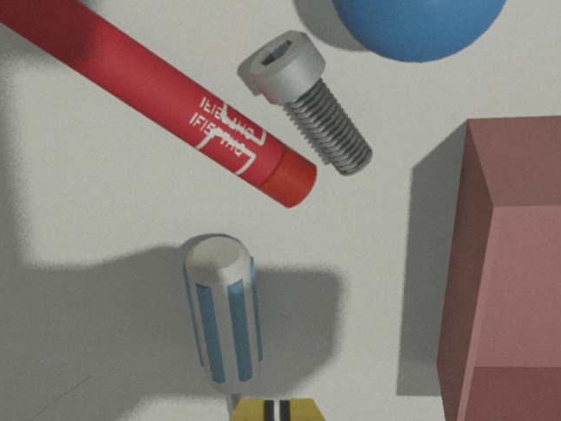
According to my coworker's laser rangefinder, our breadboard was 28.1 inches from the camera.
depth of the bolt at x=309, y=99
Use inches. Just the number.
7.1
